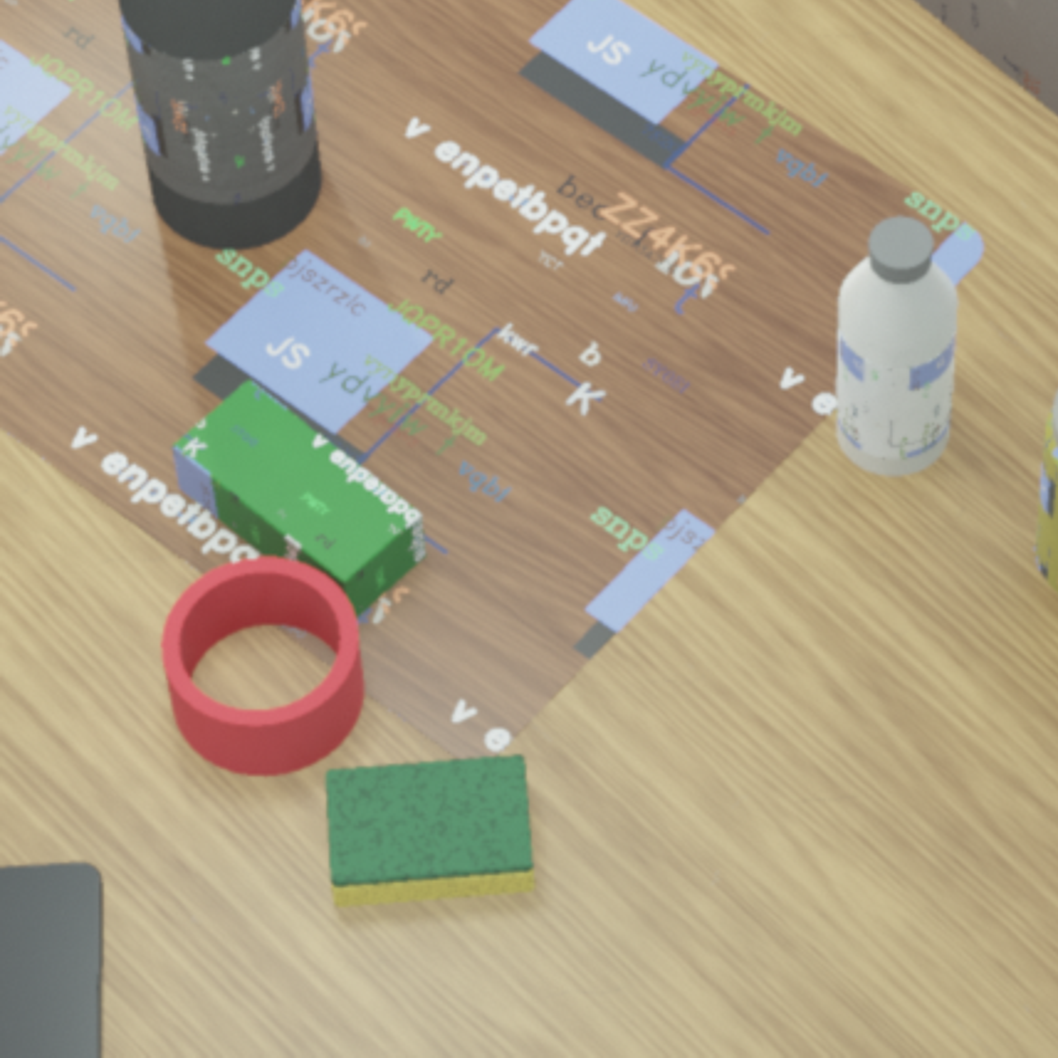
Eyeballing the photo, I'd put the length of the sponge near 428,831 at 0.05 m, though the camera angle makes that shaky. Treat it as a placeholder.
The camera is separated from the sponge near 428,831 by 2.24 m.
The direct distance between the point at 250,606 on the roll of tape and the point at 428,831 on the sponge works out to 0.16 m.
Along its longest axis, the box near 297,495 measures 0.12 m.
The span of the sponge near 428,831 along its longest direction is 0.09 m.
